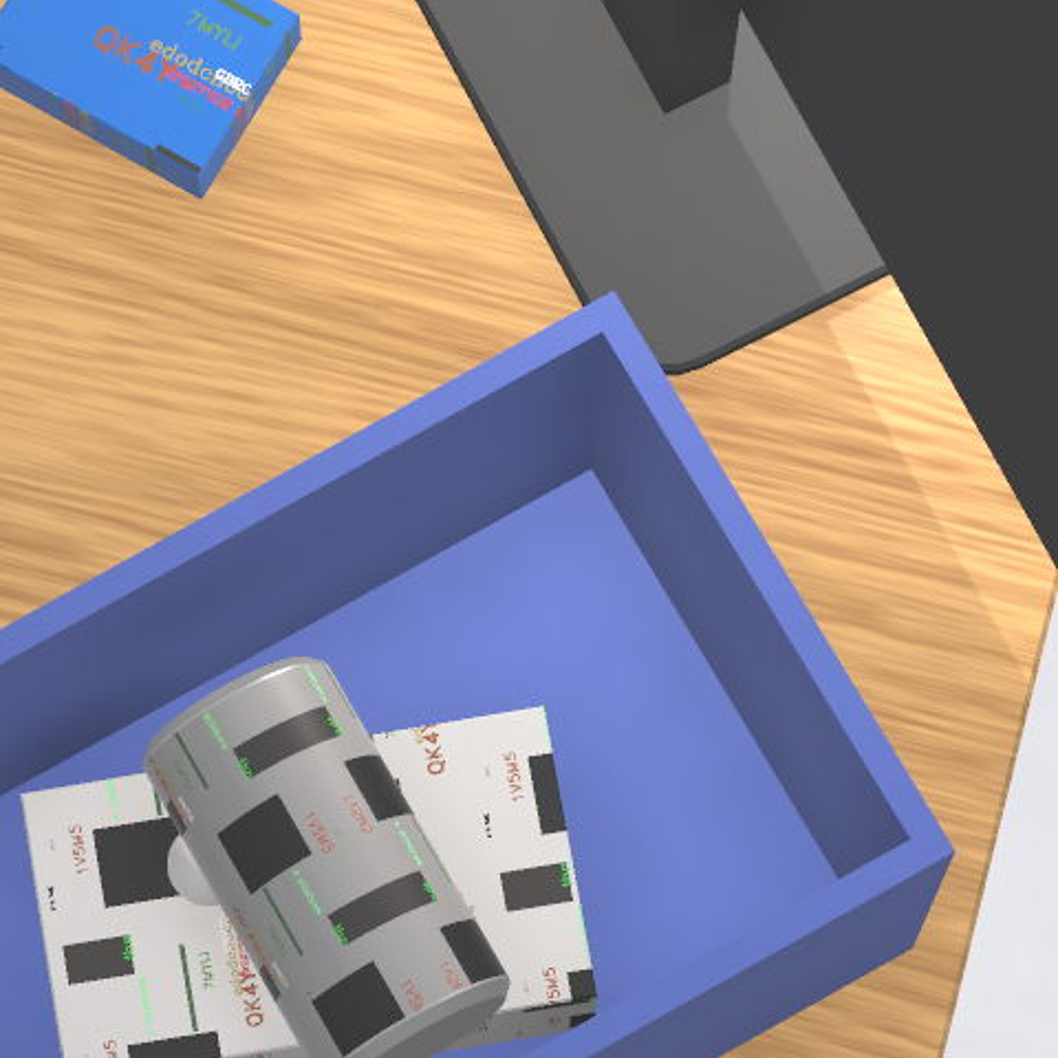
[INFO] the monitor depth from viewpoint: 6 feet
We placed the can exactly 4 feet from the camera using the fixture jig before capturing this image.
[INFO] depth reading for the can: 4 feet
